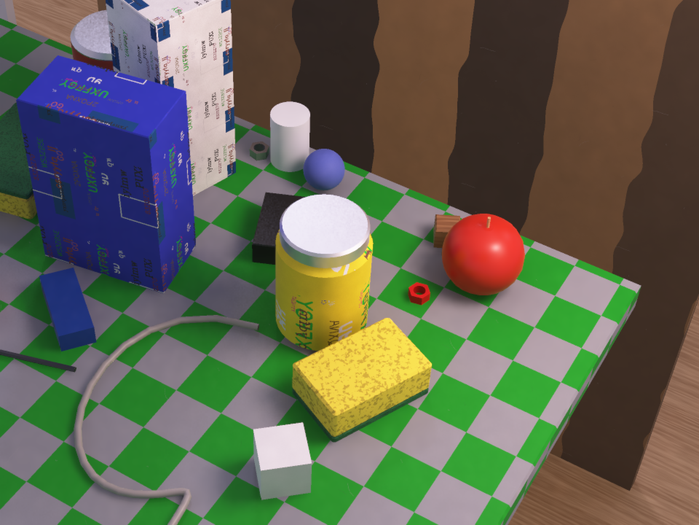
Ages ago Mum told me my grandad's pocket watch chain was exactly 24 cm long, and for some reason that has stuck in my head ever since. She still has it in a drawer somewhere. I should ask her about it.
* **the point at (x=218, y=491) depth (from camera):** 90 cm
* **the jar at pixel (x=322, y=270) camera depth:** 92.9 cm
